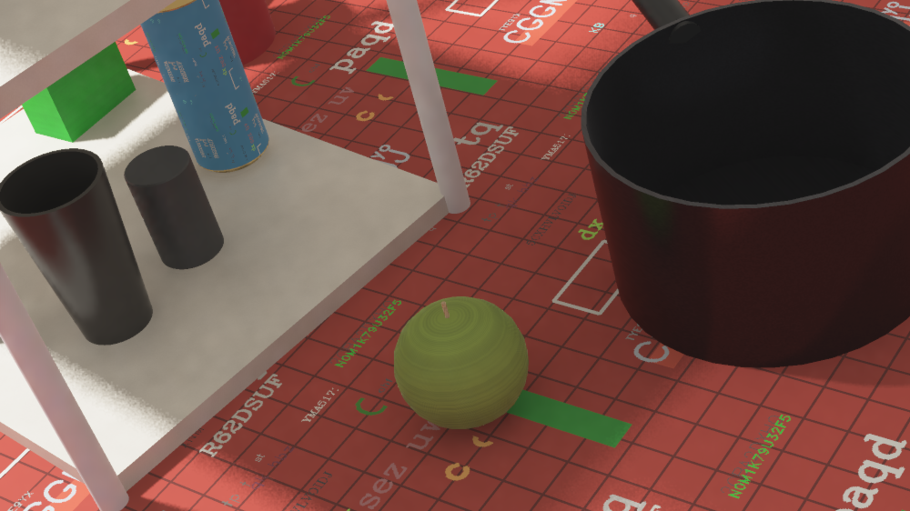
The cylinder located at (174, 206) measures 1.6 in across.
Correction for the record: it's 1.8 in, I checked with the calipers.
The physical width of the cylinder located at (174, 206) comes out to 1.8 in.
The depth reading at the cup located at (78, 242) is 38.8 in.
